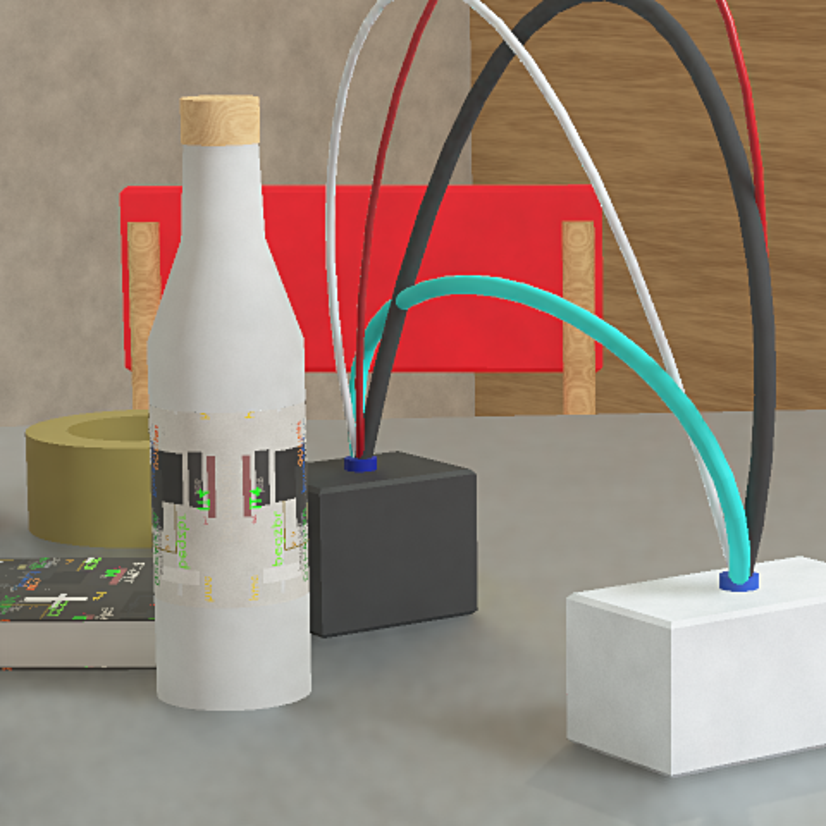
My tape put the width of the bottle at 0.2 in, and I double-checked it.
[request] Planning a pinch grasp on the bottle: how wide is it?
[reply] 0.2 in can't be right. It looks like about 0.2 ft.
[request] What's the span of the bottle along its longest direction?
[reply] ~0.8 ft
